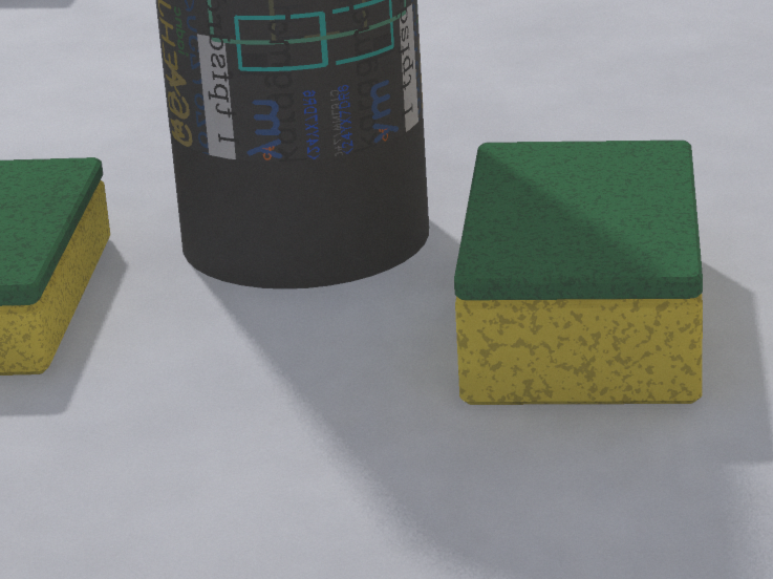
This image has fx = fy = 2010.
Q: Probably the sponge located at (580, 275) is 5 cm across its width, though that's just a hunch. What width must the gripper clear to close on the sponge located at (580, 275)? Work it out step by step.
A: Distance ~ 50.3 cm
Endpoints: (455, 273), (702, 271)
Size in the image = sqrt((702 - 455)**2 + (273 - 271)**2) = 247 px
True size = distance * size in the image / focal length = 50.3 * 247 / 2010 = 6.2 cm
